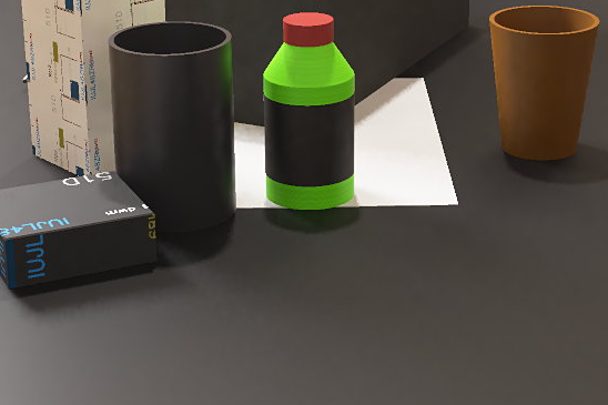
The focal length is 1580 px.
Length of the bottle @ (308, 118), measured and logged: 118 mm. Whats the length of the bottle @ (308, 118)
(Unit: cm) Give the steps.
Real size = 11.8 cm, as given
There's nothing to calculate: the length is 11.8 cm.
